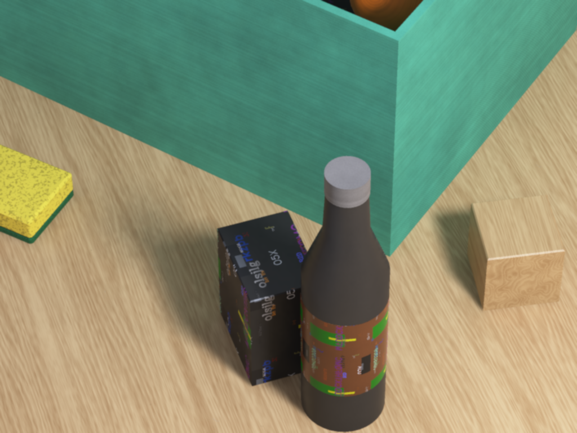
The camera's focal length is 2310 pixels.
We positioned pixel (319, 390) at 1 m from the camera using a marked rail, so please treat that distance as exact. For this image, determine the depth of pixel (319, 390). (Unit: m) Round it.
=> That's 1 m.
